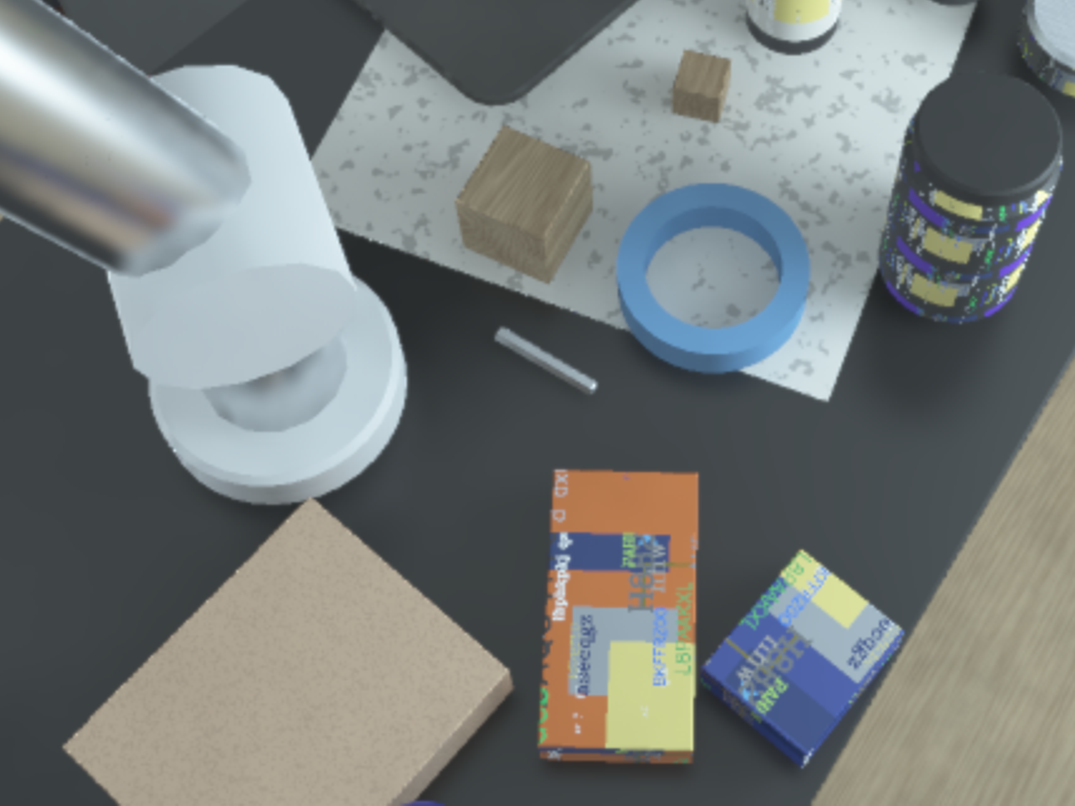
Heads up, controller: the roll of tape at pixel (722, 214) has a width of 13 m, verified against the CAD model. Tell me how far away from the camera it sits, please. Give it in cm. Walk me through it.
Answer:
13 m can't be right, so I'll go by the picture.
Real span: about 10.3 cm
Endpoints: (619, 277), (807, 277)
Span in the image = 807 - 619 = 188 px
Focal length: about 1790 px
Depth = focal length * real span / span in the image = 1790 * 10.3 / 188 = 98.1 cm
